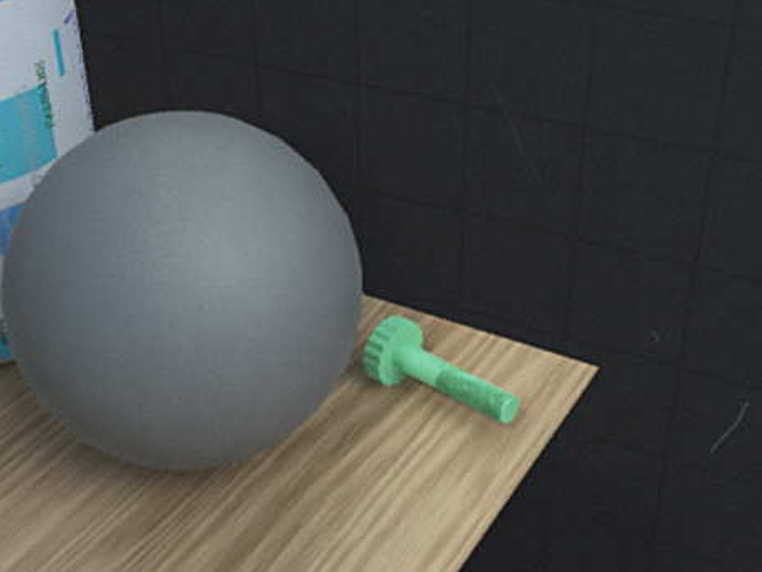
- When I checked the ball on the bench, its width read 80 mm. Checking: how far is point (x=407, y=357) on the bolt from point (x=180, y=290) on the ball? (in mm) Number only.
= 88
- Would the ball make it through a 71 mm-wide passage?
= No.
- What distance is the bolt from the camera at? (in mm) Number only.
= 321
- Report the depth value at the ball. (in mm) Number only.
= 250
